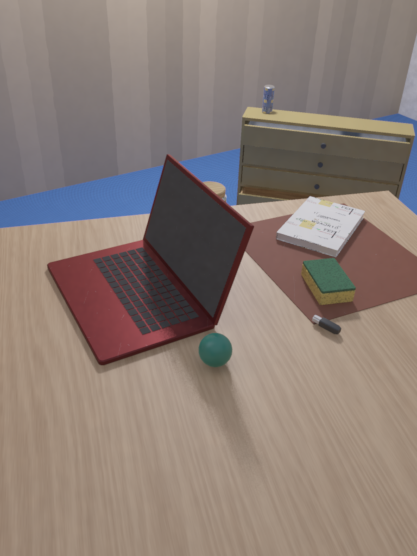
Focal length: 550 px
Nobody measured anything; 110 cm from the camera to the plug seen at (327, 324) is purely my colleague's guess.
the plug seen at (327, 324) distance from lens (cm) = 100.2
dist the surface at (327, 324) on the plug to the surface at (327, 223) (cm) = 36.5
